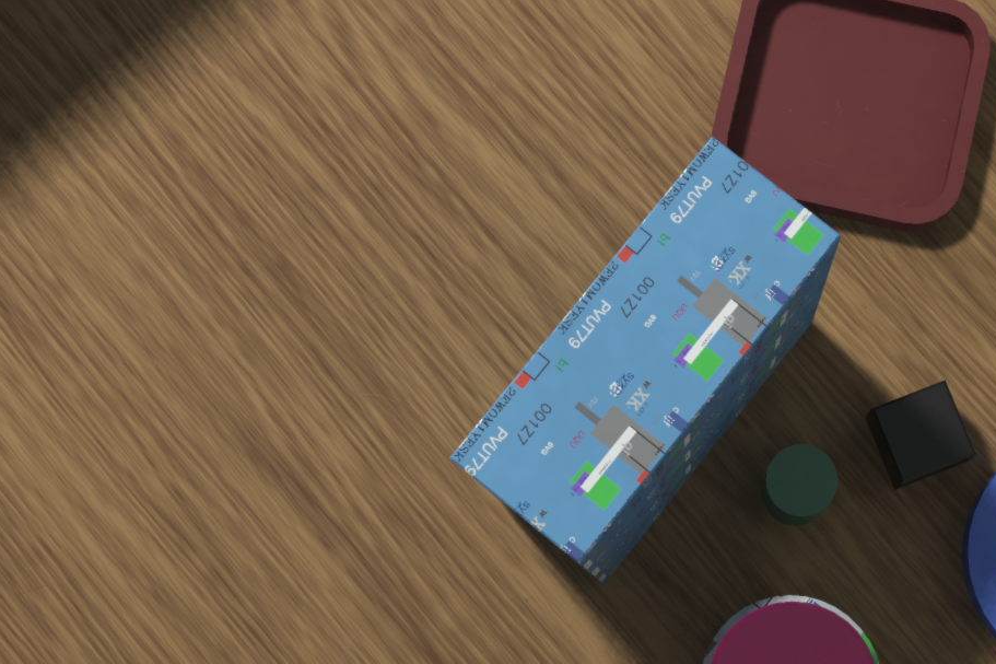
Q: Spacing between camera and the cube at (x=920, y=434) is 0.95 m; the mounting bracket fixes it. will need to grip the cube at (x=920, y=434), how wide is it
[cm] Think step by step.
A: Distance = 95.0 cm (given)
Edge pixels: (879, 451), (960, 418)
Size in the image = sqrt((960 - 879)**2 + (451 - 418)**2) = 87 px
Focal length ~ 2070 px
Physical size = distance * size in the image / focal length = 95.0 * 87 / 2070 = 4.0 cm
